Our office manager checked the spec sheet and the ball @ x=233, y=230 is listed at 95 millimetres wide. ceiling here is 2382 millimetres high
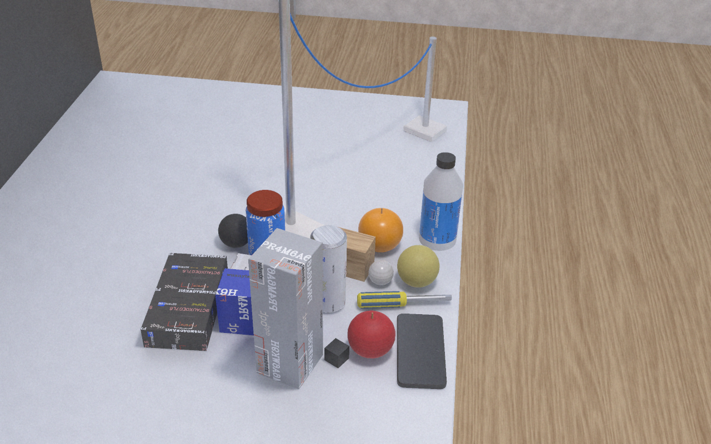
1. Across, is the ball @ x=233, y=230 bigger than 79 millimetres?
yep
